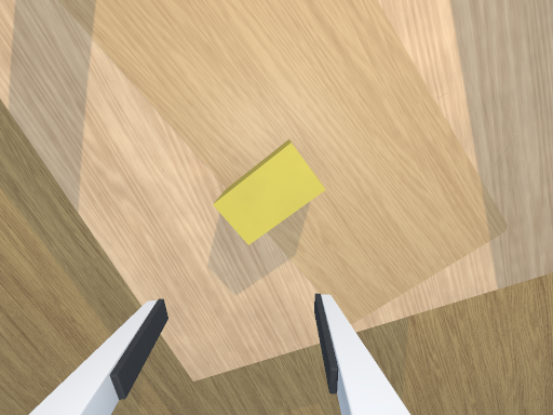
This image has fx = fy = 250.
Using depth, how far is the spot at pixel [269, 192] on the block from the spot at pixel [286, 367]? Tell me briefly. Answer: ~148.9 cm
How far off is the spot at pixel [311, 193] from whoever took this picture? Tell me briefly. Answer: Around 26.4 cm.
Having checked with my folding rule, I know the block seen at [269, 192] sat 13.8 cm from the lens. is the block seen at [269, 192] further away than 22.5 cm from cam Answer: No
